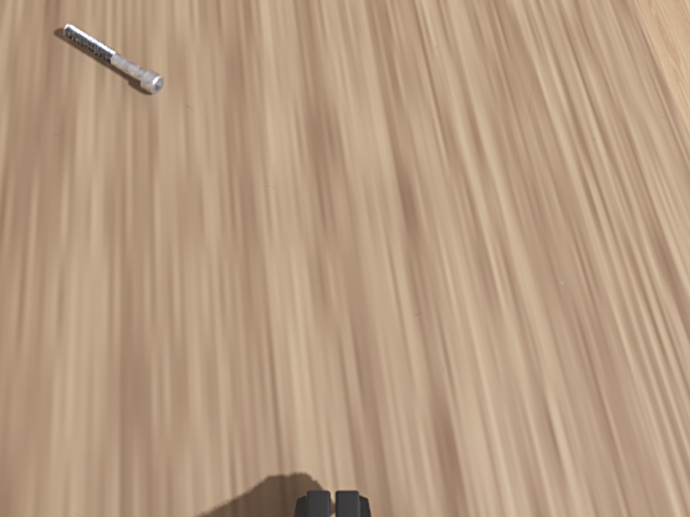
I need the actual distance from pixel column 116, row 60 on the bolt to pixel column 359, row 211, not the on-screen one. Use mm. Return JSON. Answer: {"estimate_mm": 84}
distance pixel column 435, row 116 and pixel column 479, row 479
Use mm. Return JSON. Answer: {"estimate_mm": 115}
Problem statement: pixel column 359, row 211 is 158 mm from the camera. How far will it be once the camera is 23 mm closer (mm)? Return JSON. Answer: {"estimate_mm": 135}
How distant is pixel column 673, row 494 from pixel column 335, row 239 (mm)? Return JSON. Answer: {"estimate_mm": 122}
